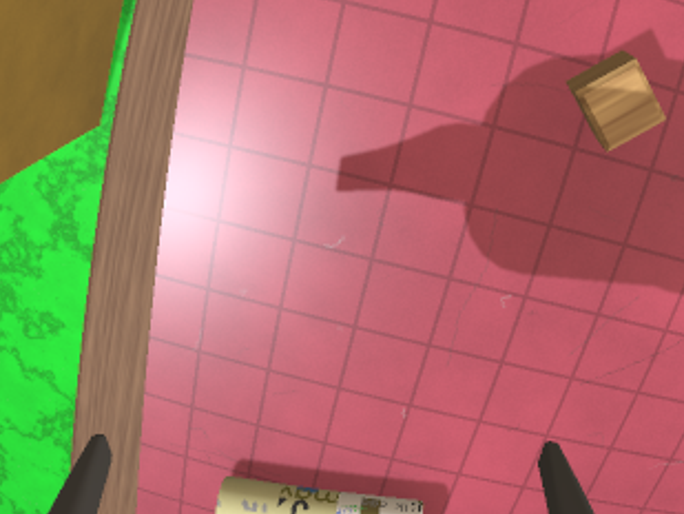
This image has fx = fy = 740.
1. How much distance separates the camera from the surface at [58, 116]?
81.5 cm
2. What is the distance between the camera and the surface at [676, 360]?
21.8 cm
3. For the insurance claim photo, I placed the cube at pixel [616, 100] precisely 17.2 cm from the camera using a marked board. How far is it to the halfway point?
8.6 cm
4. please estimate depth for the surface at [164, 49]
20.3 cm
